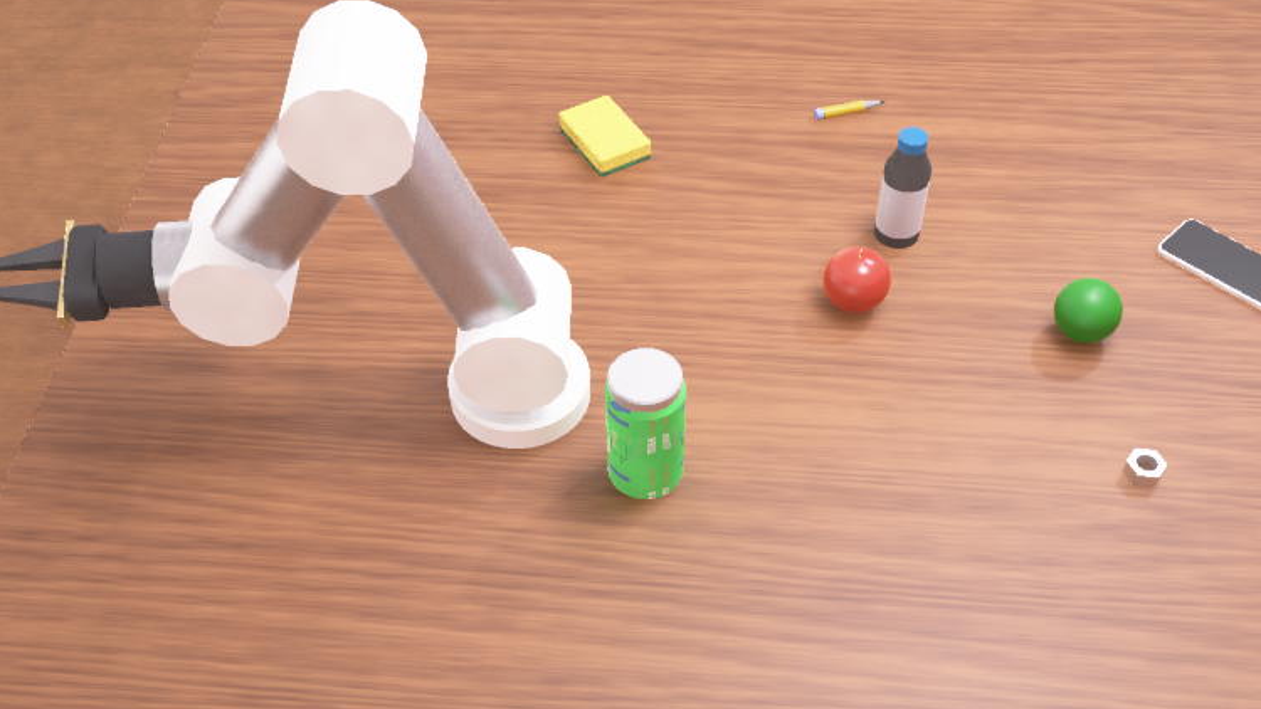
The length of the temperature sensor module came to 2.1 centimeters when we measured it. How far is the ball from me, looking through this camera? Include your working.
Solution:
Physical size ≈ 6.4 cm
Edges: (1055, 309), (1122, 309)
Size in pixels = 1122 − 1055 = 67 px
Focal length ≈ 1420 px
Depth = focal length × physical size ÷ size in pixels = 1420 × 6.4 ÷ 67 = 135.6 cm
